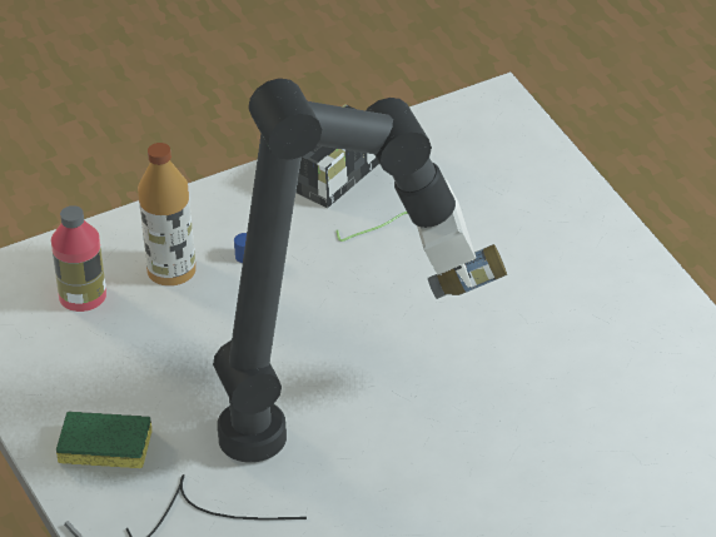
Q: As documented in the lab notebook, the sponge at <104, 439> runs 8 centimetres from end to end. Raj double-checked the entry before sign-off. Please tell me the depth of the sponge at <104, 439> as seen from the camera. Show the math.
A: Actual span: about 8.0 cm (given)
Opposite edges: (60, 437), (148, 442)
Span in the image = sqrt((148 - 60)^2 + (442 - 437)^2) = 88 px
Focal length: about 3100 px
Depth = focal length * actual span / span in the image = 3100 * 8.0 / 88 = 281.8 cm
